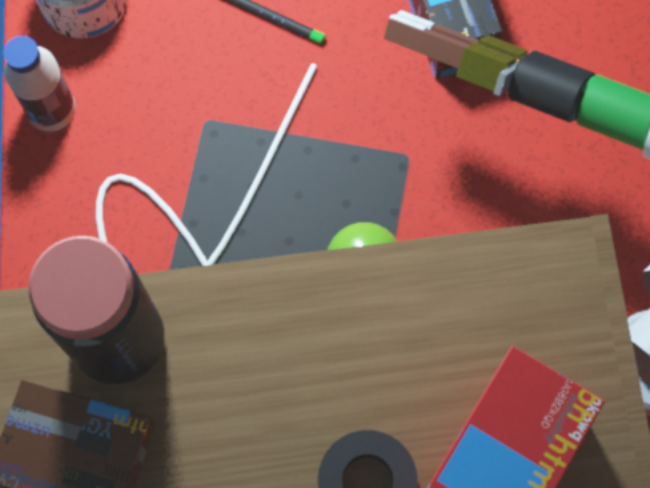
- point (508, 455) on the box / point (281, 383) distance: 16.4 cm
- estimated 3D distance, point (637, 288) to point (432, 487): 54.3 cm
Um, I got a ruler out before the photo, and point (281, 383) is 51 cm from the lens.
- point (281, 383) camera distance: 51 cm
